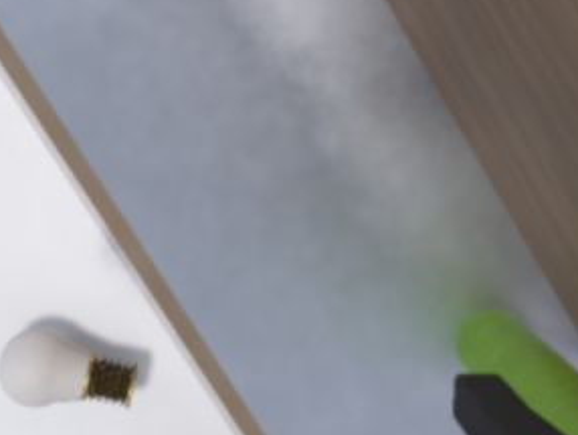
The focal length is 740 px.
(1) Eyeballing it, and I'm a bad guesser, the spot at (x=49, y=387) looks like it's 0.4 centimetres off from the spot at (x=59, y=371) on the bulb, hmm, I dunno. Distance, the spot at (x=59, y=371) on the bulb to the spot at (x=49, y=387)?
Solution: I get 0.5 centimetres.
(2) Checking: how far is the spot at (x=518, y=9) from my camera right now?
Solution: It's about 51.8 centimetres away.
